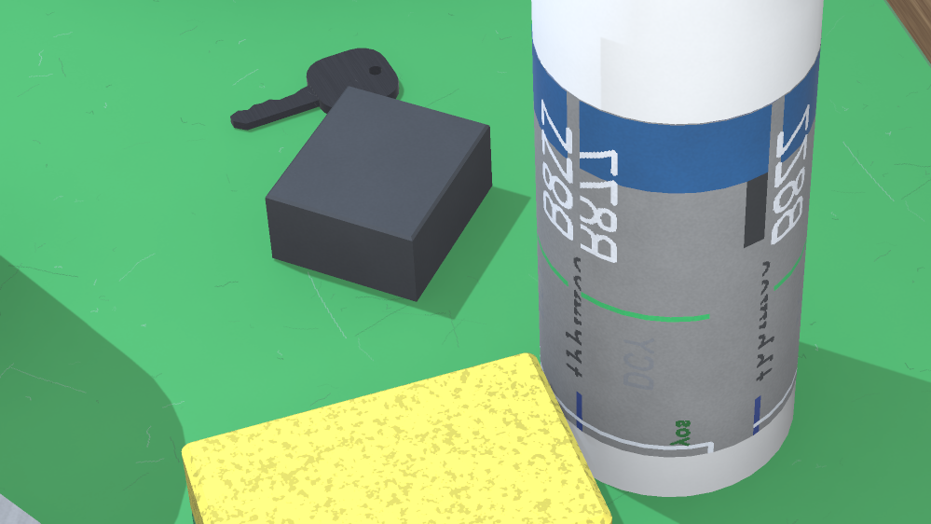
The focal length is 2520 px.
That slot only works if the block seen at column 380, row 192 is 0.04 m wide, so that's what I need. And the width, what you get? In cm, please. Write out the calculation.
Depth ≈ 68.5 cm
Edge pixels: (290, 163), (470, 218)
Apparent size = sqrt((470 - 290)^2 + (218 - 163)^2) = 188 px
Real size = depth * apparent size / focal length = 68.5 * 188 / 2520 = 5.1 cm
